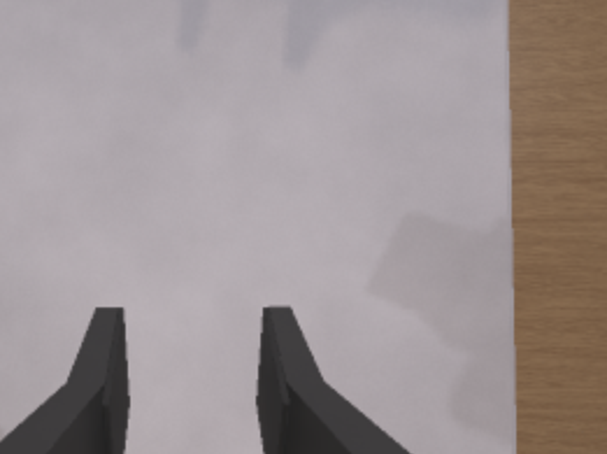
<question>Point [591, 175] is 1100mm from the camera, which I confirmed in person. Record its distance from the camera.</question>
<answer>1100mm</answer>
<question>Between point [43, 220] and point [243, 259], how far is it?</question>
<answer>72mm</answer>
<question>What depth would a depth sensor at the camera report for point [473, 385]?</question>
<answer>196mm</answer>
